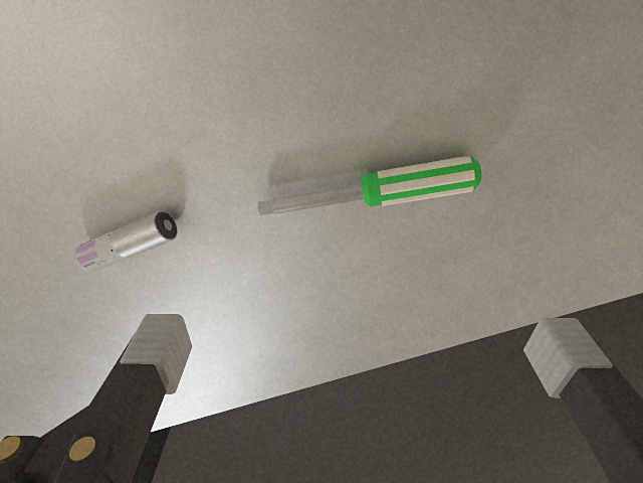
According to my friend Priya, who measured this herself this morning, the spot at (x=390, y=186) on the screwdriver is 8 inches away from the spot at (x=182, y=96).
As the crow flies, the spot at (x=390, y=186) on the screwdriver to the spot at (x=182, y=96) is 8 inches.
